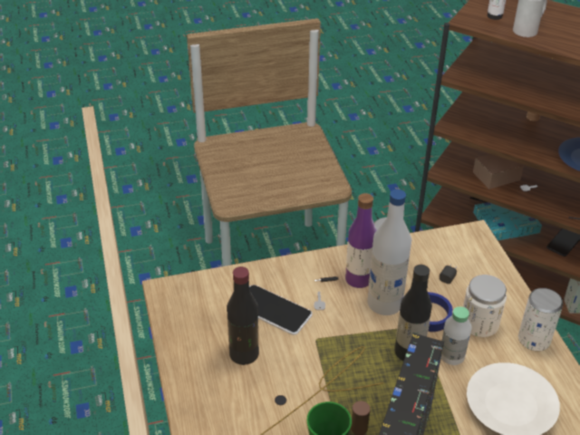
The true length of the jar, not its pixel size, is 0.13 m.
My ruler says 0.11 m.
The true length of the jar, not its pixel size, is 0.11 m.
